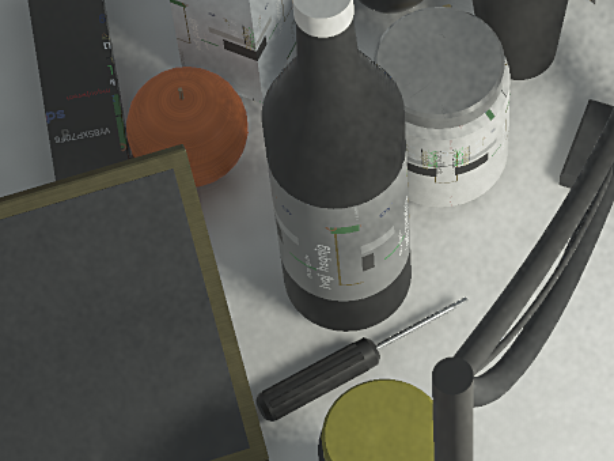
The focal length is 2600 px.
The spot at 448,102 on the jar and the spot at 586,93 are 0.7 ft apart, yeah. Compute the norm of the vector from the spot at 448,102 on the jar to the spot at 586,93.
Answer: 0.7 ft
